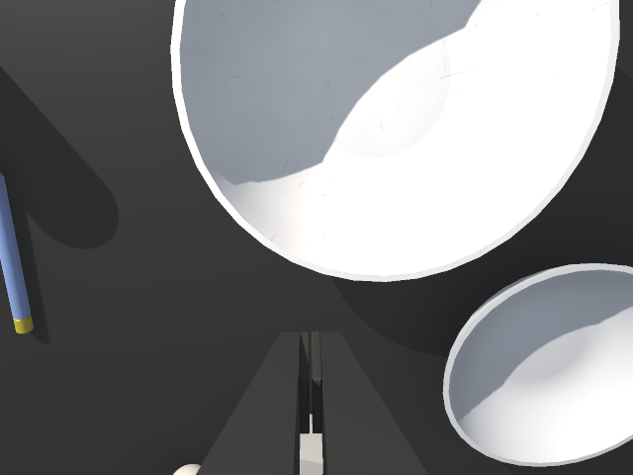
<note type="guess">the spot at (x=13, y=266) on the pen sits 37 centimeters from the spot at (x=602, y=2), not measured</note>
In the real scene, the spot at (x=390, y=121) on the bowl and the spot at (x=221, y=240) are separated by 10 centimeters, point to point.
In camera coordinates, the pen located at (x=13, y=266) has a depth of 21 centimeters.
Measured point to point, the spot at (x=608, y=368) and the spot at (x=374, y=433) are 24 centimeters apart.
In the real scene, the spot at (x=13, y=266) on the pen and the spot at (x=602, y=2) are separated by 28 centimeters, point to point.
